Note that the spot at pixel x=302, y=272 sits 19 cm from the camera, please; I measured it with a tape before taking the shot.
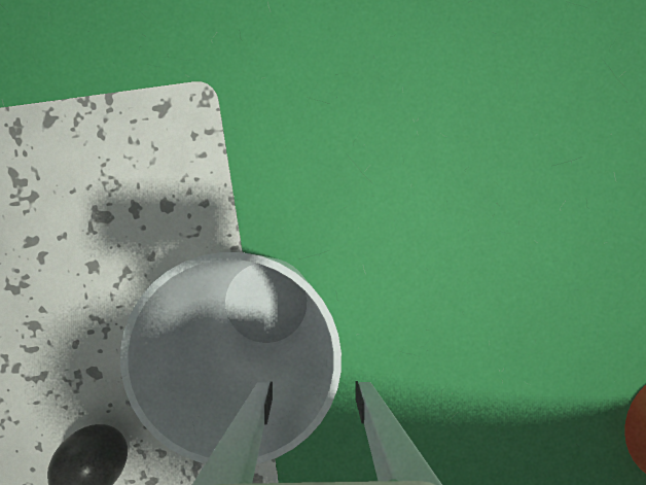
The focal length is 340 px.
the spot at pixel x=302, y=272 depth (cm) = 19
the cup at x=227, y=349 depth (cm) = 17
